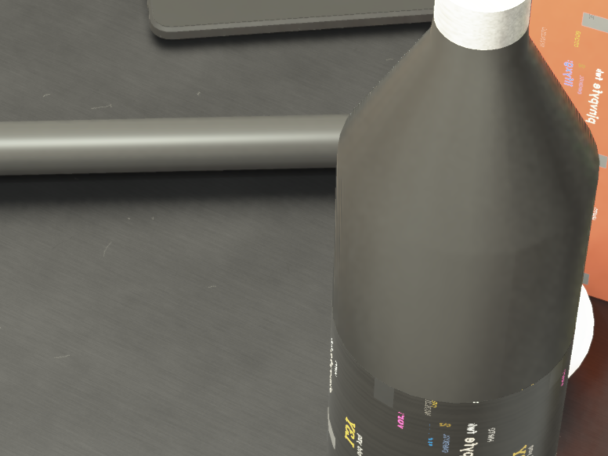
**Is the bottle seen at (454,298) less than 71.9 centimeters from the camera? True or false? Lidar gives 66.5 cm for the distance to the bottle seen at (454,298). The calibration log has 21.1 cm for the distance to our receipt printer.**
true

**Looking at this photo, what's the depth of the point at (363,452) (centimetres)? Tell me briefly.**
73.6 centimeters.

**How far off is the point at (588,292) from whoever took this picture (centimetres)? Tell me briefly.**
90.3 centimeters.

